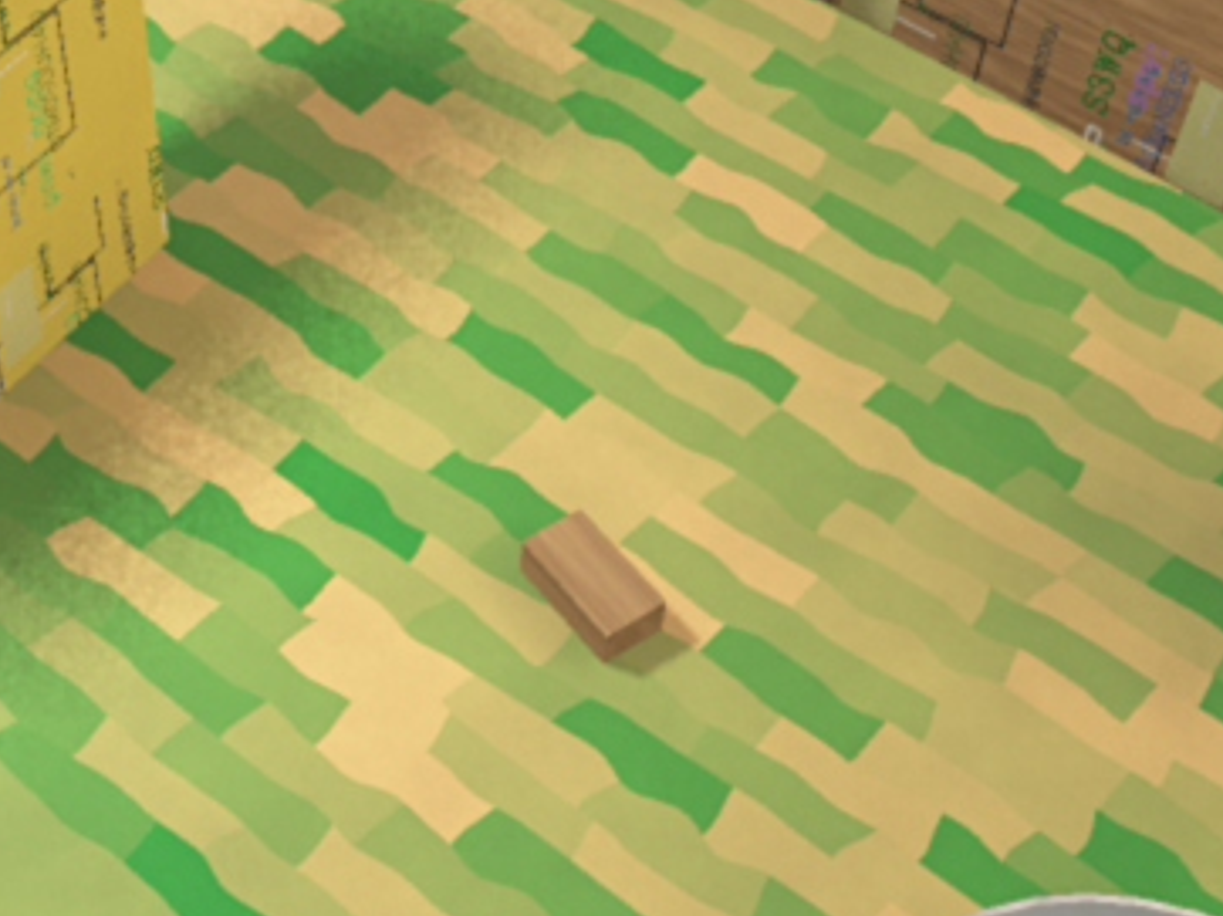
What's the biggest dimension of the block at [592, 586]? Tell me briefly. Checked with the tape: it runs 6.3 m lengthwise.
About 6.3 cm, going by the photo. Is 6.3 m a typo?
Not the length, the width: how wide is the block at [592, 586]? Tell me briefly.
3.7 cm, roughly.
